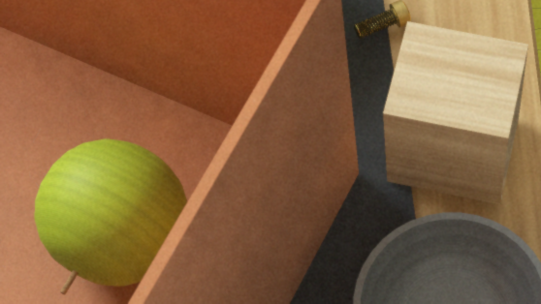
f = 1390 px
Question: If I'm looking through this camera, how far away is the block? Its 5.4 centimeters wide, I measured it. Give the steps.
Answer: True size ≈ 5.4 cm (as stated)
Endpoints: (387, 98), (516, 124)
Apparent size = √((516 − 387)² + (124 − 98)²) = 132 px
Depth = focal length × true size ÷ apparent size = 1390 × 5.4 ÷ 132 = 56.9 cm
